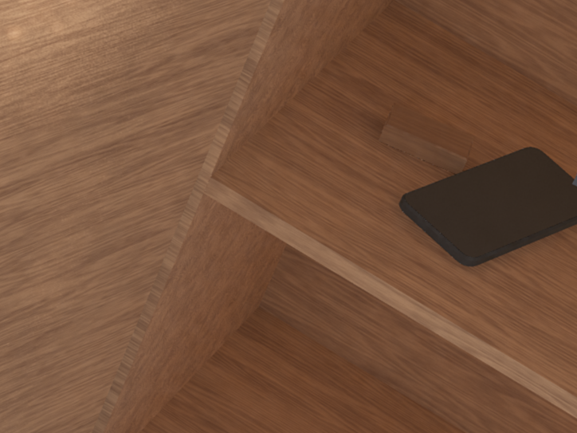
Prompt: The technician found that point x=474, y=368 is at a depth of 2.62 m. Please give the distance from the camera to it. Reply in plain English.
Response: According to the information above, 2.62 m.

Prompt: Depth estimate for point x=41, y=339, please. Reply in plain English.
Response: Depth: 2.25 m.

